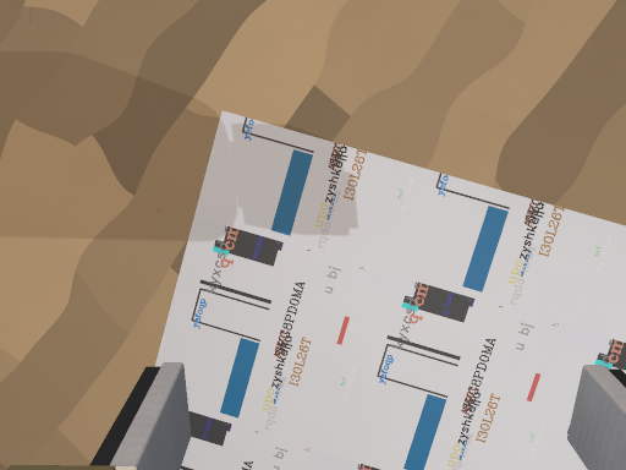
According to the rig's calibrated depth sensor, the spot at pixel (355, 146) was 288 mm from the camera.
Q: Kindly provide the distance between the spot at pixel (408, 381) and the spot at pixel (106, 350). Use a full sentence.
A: A straight line from the spot at pixel (408, 381) to the spot at pixel (106, 350) would be 194 mm long.
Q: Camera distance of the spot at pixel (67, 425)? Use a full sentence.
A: The scene depth at the spot at pixel (67, 425) is 313 mm.
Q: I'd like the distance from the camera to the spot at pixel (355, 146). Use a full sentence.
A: The distance between the lens and the spot at pixel (355, 146) is 288 mm.
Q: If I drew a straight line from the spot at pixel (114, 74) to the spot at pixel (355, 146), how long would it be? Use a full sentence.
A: Measured in 3D, the distance from the spot at pixel (114, 74) to the spot at pixel (355, 146) is 154 mm.
